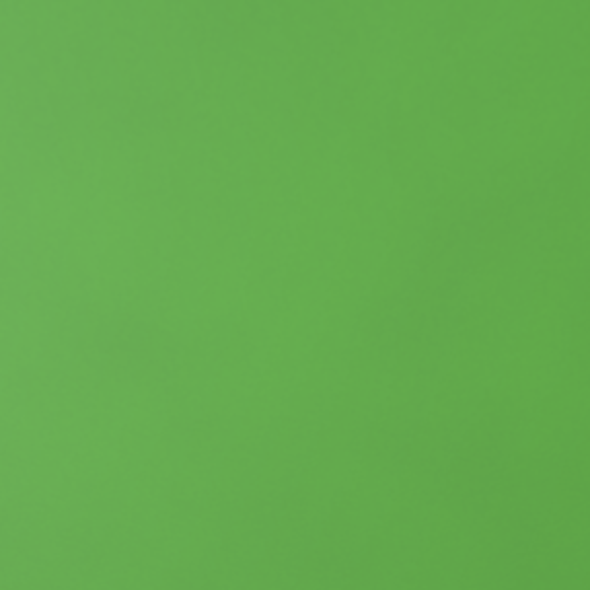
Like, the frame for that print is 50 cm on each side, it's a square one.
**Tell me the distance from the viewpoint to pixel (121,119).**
Roughly 10.8 cm.

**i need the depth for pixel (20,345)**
Roughly 11.7 cm.

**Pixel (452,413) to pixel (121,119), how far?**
Roughly 5.4 cm.

